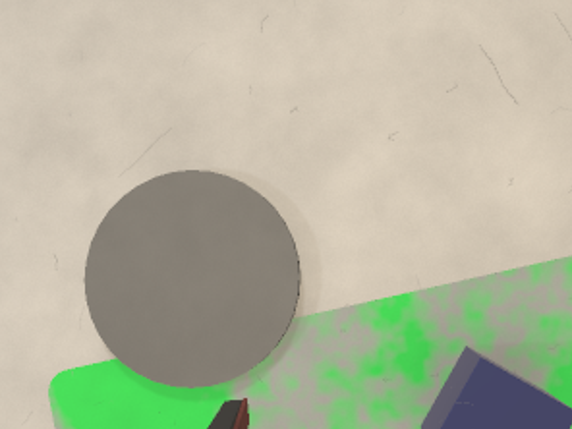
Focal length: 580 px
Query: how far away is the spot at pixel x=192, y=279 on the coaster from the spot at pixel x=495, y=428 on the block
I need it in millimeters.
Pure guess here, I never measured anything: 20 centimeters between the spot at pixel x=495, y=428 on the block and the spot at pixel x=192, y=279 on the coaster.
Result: 144 mm
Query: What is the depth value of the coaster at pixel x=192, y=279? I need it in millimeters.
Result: 265 mm
